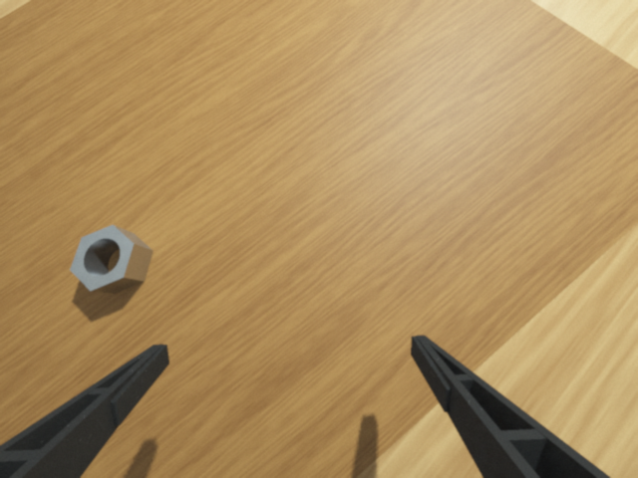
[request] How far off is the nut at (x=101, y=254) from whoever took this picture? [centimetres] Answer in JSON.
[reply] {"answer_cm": 17}
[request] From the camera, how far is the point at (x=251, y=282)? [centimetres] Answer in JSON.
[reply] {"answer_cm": 16}
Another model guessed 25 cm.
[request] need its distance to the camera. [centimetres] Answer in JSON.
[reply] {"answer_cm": 16}
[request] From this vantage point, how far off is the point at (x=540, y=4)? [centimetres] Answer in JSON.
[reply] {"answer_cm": 20}
